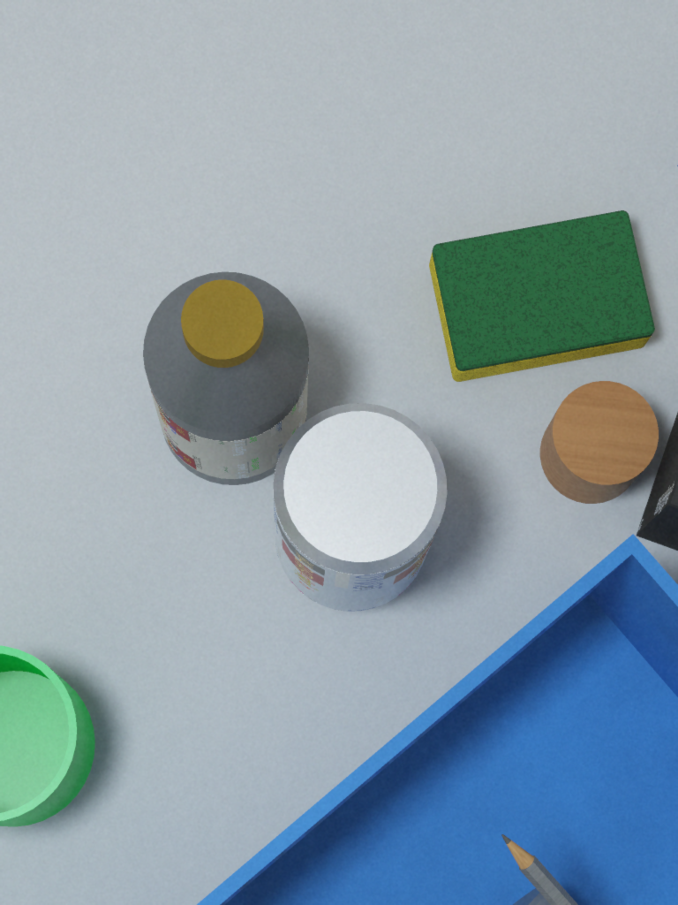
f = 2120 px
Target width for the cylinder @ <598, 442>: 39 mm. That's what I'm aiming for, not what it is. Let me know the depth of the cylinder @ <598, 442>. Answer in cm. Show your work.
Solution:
Physical size ≈ 4.4 cm
Edge pixels: (553, 415), (643, 469)
Apparent size = √((643 − 553)² + (469 − 415)²) = 105 px
Distance from the camera = focal length × physical size / apparent size = 2120 × 4.4 / 105 = 88.8 cm
